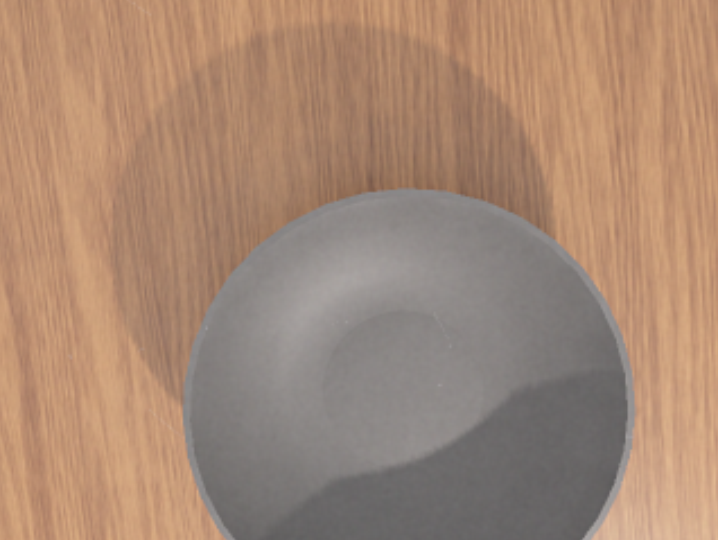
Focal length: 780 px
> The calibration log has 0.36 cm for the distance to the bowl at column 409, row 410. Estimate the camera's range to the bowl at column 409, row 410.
Roughly 0.361 metres. The 0.36 cm figure must have the wrong number or unit.
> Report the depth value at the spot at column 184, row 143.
0.356 metres
